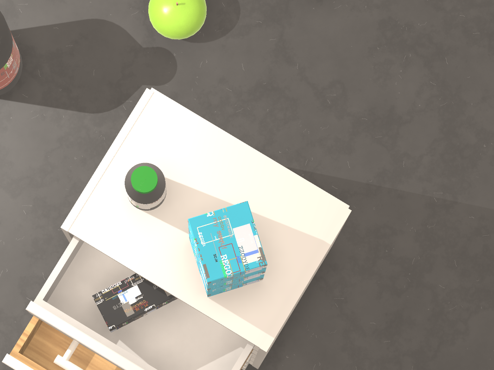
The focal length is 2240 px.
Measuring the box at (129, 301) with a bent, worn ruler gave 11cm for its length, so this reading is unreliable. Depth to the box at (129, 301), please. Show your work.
Actual span ≈ 7.3 cm
Edge pixels: (101, 314), (157, 285)
Span in the image = √((157 − 101)² + (314 − 285)²) = 63 px
Depth = focal length × actual span ÷ span in the image = 2240 × 7.3 ÷ 63 = 259.6 cm
